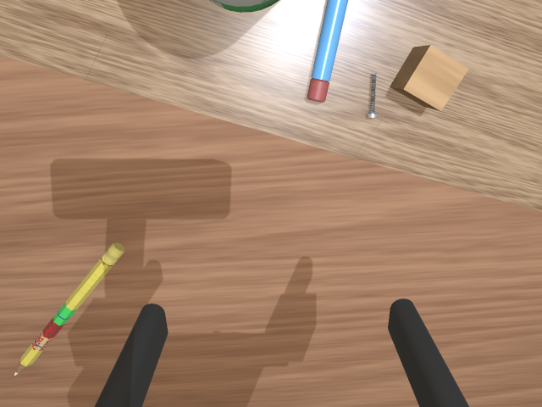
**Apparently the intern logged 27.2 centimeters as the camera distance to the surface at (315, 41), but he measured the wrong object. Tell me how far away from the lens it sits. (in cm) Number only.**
21.8

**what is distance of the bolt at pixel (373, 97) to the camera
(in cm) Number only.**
22.5

